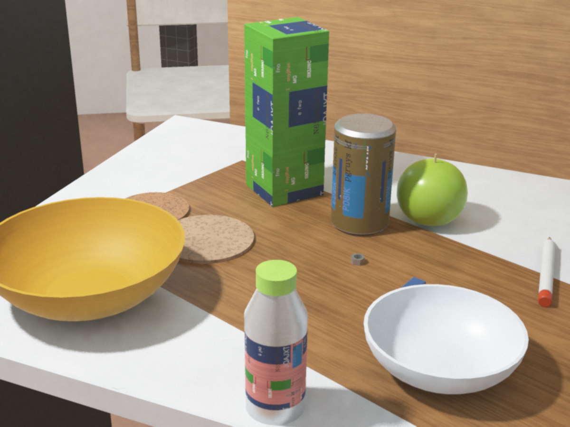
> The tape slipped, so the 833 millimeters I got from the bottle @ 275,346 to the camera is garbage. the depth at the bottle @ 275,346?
616 millimeters
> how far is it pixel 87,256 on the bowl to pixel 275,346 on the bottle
318 millimeters
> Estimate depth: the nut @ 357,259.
866 millimeters
